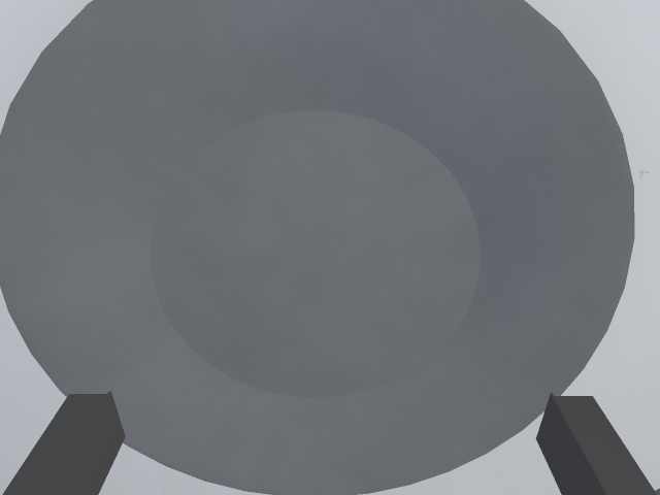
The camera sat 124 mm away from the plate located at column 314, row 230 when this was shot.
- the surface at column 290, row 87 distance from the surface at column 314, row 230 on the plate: 38 mm
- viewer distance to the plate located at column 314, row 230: 124 mm
